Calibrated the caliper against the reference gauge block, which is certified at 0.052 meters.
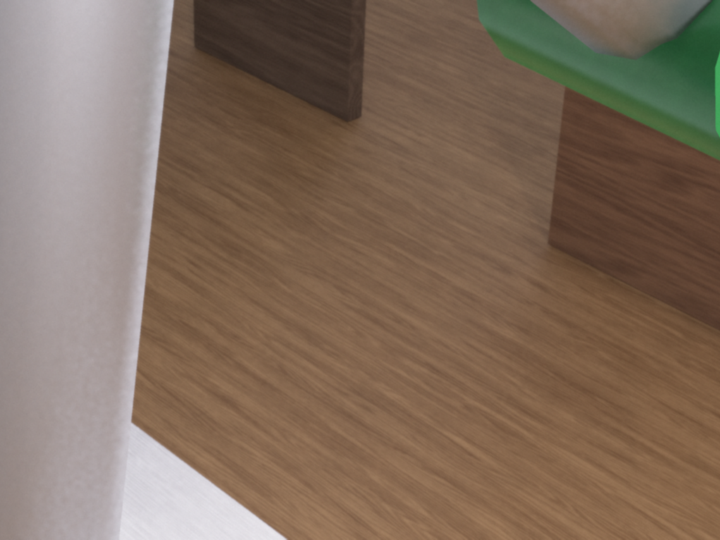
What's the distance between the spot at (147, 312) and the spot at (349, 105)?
0.731 meters
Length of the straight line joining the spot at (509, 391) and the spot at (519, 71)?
1.111 meters
